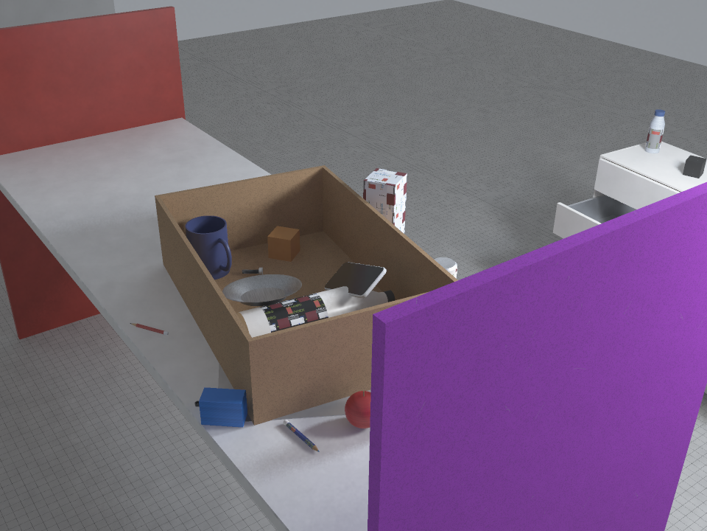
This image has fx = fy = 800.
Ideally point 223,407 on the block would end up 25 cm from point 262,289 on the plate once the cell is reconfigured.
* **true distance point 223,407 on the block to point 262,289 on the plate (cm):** 32
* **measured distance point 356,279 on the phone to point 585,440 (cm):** 59
